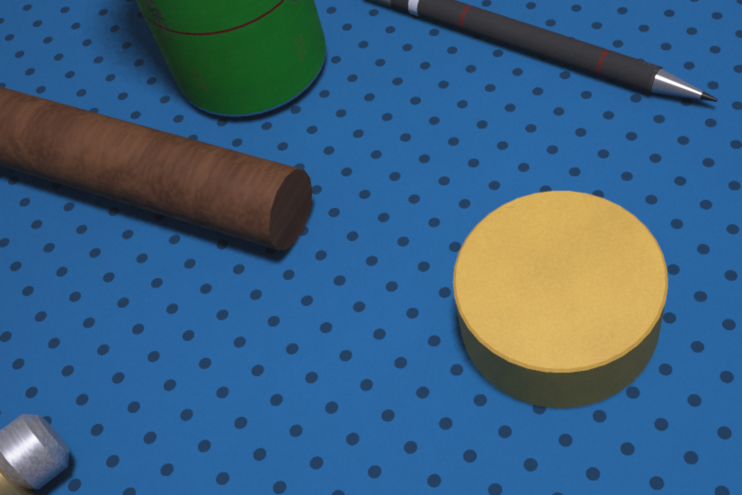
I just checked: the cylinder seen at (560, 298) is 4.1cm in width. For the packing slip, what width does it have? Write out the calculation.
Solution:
Physical span ≈ 4.1 cm (from the question)
So the width is 4.1 cm.
